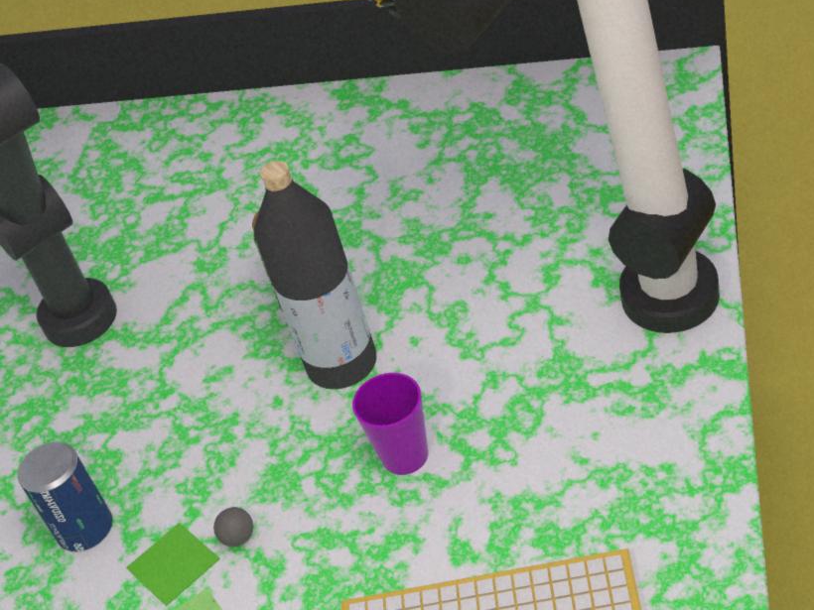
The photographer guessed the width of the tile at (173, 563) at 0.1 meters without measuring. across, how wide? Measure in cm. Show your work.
Distance from the camera ≈ 159.4 cm
Edge pixels: (146, 587), (199, 540)
Apparent size = sqrt((199 - 146)^2 + (587 - 540)^2) = 71 px
Focal length ≈ 1470 px
Physical size = distance from the camera * apparent size / focal length = 159.4 * 71 / 1470 = 7.7 cm
